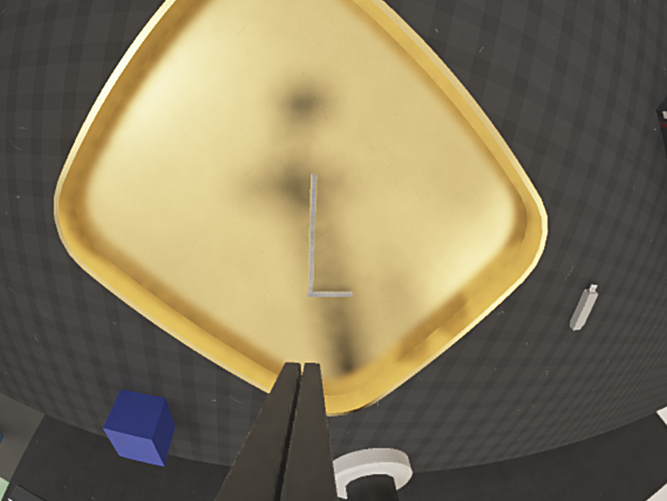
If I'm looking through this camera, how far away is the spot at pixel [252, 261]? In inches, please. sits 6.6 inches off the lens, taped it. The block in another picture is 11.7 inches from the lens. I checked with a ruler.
6.6 inches.

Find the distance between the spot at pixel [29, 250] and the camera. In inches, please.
Around 6 inches.

